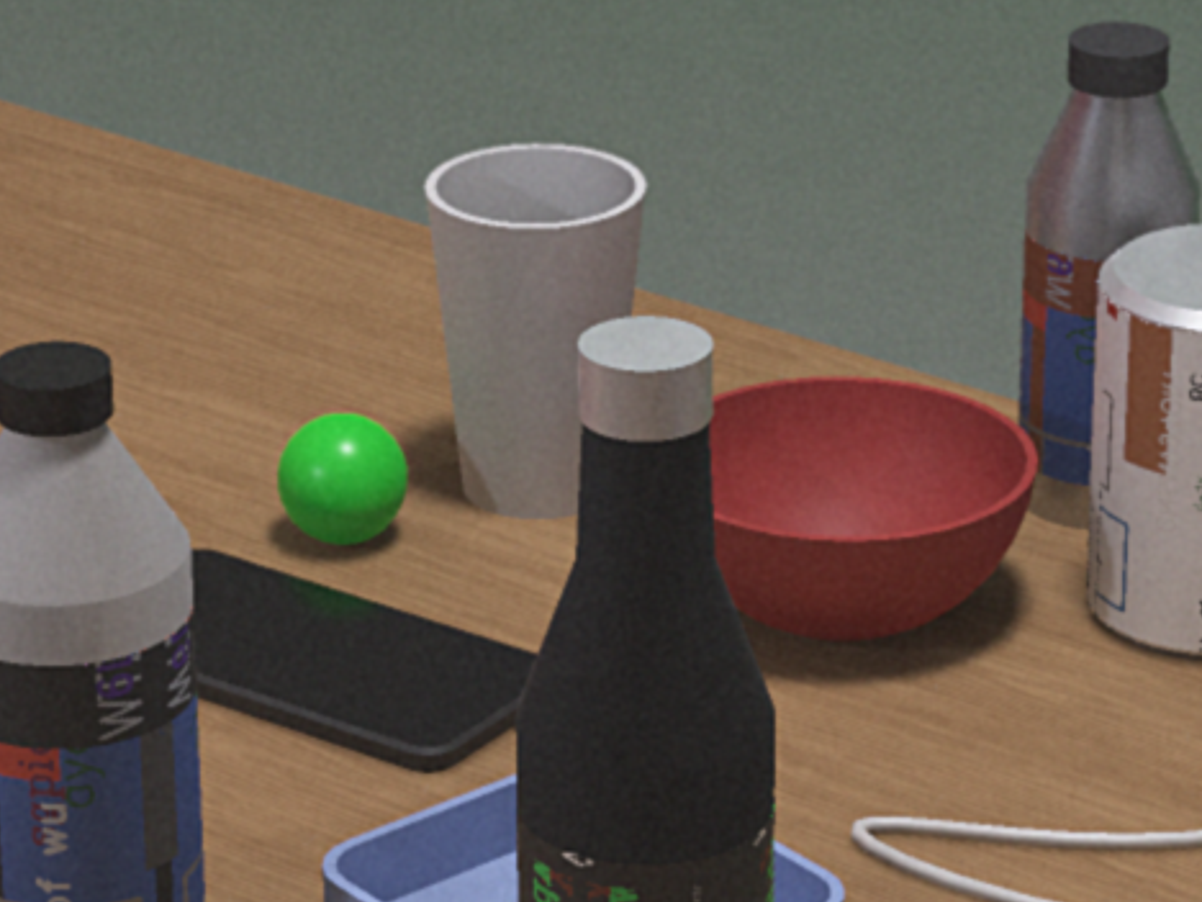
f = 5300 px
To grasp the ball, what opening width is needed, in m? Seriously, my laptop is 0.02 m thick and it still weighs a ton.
My estimate is 0.04 m.
